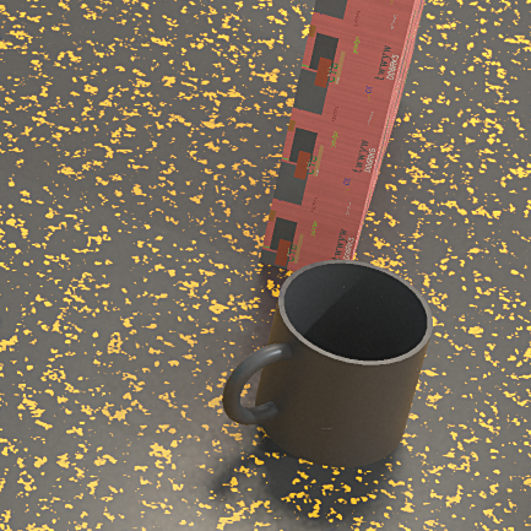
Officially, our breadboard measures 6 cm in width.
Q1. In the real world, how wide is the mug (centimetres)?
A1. It measures about 9 cm.

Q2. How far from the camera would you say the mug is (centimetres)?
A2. Depth: 153 cm.

